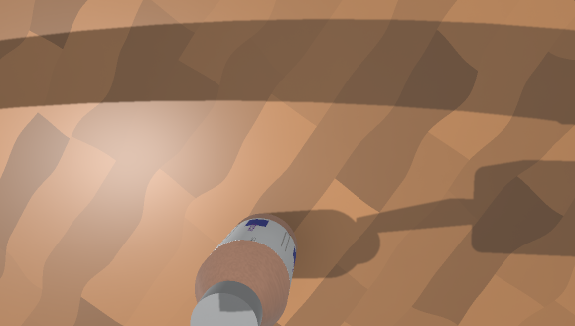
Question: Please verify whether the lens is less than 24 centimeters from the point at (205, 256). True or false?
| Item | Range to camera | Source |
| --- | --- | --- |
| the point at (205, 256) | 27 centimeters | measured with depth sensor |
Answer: false

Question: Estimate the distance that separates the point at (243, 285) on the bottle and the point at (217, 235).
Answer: 11 centimeters

